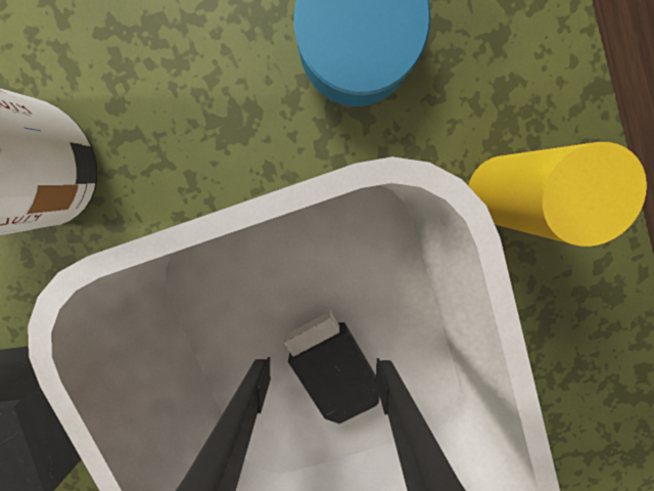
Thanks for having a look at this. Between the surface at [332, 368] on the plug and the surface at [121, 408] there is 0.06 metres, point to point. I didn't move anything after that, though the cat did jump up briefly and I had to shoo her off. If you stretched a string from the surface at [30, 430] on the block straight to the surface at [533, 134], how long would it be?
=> 0.171 metres
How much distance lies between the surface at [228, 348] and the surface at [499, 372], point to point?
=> 0.088 metres
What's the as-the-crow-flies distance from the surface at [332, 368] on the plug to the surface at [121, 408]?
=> 0.06 metres
